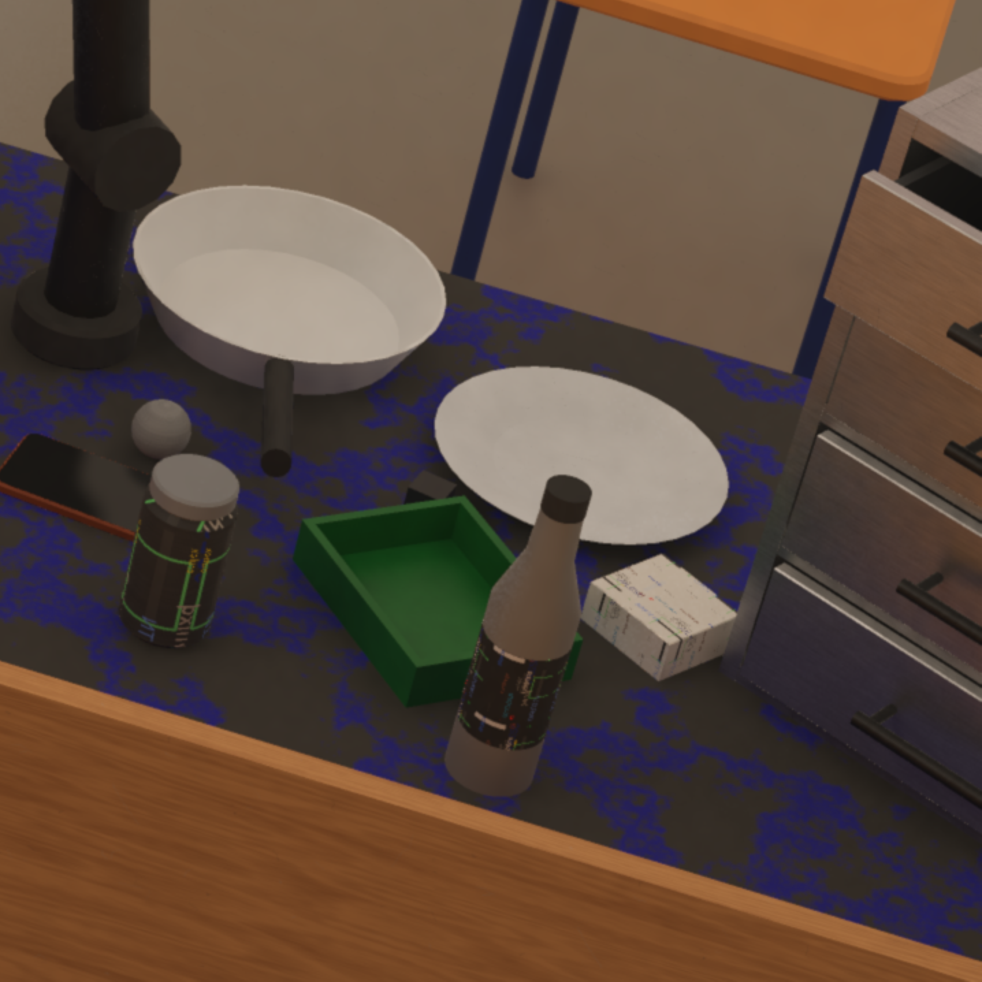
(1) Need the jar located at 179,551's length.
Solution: 0.13 m.
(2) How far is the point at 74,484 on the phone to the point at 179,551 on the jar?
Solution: 0.19 m.
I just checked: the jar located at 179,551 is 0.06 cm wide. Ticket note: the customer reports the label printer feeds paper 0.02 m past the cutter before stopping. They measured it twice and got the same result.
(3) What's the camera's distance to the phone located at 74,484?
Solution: 3.07 m.
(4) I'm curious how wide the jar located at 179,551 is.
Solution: That 0.06 cm doesn't fit this picture. I'd estimate 0.06 m.
